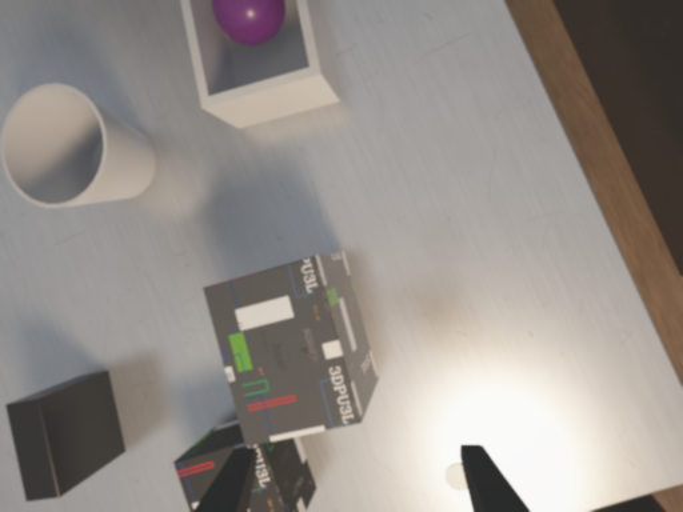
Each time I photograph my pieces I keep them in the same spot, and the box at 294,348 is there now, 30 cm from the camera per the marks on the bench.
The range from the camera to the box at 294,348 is 30 cm.
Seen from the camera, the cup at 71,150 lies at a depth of 40.6 cm.
